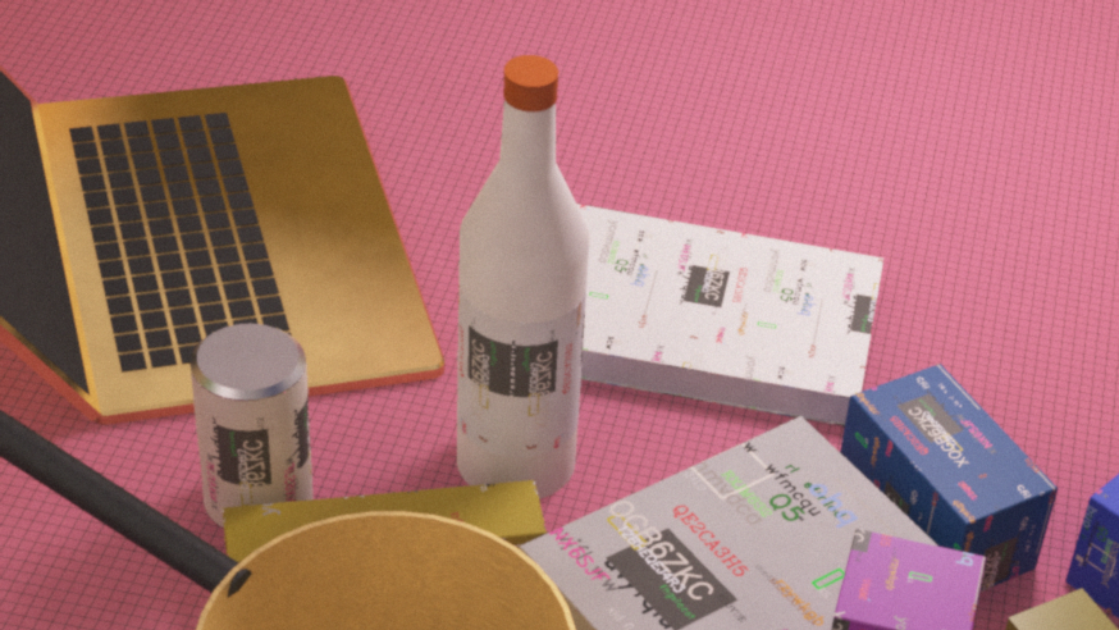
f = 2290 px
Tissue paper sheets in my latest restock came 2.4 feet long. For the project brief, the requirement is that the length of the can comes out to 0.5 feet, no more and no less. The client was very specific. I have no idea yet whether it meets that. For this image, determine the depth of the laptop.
5.1 feet.
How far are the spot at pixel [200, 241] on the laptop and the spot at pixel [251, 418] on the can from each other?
1 foot.
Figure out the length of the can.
0.4 feet.
